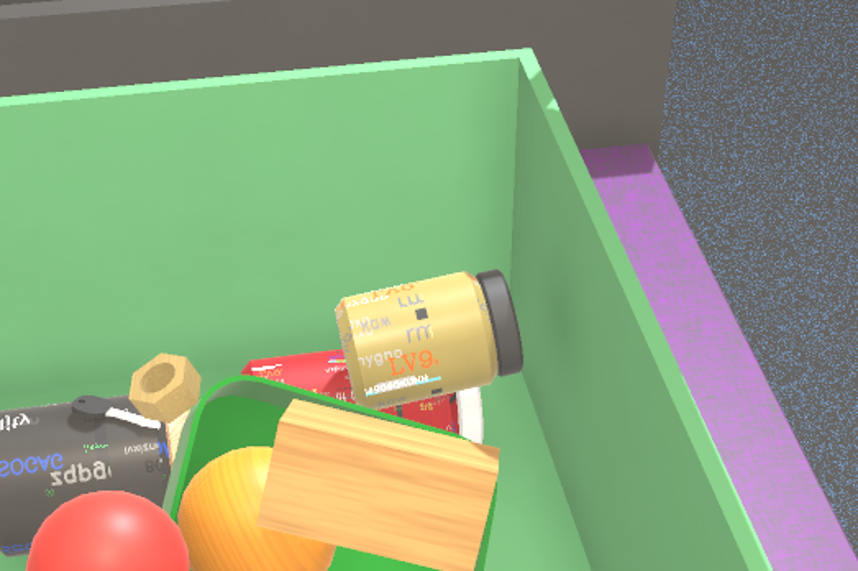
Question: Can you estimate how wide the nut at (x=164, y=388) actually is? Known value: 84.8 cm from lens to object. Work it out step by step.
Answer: Depth = 84.8 cm (as stated)
Edge pixels: (138, 408), (193, 367)
Size in pixels = √((193 − 138)² + (408 − 367)²) = 69 px
Focal length ≈ 1610 px
Real size = depth × size in pixels ÷ focal length = 84.8 × 69 ÷ 1610 = 3.6 cm
